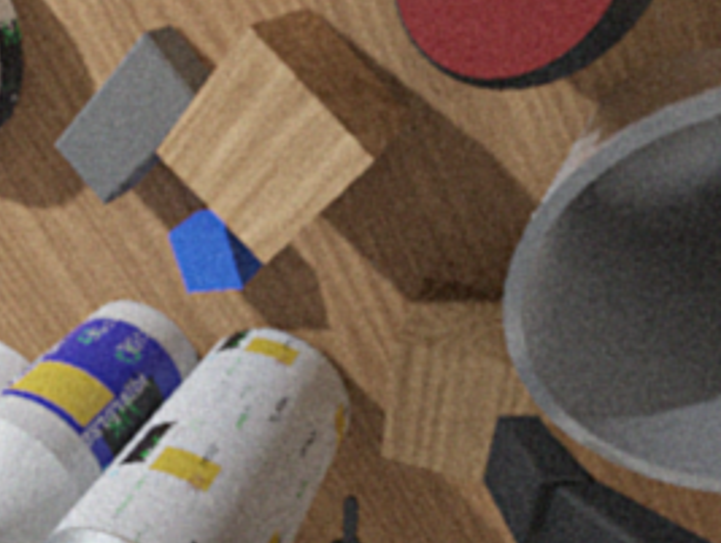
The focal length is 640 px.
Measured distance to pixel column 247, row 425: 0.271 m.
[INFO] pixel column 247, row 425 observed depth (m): 0.271
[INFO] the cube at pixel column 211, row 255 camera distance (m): 0.297
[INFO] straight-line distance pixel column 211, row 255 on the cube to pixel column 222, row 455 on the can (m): 0.095
